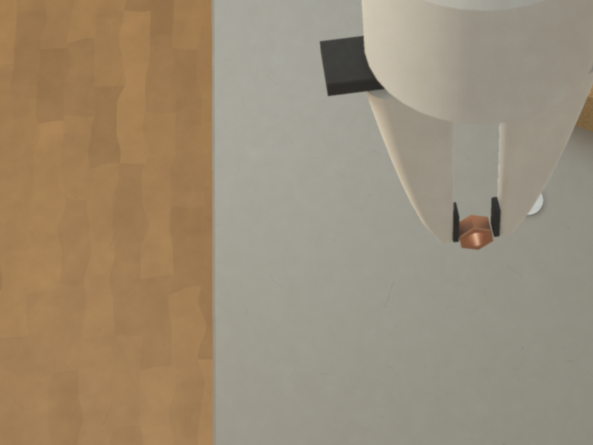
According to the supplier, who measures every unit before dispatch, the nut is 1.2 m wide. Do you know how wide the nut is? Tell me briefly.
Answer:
About 1.2cm, going by the photo. Is 1.2 m a typo?
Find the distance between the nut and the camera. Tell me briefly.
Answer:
Around 56.2cm.
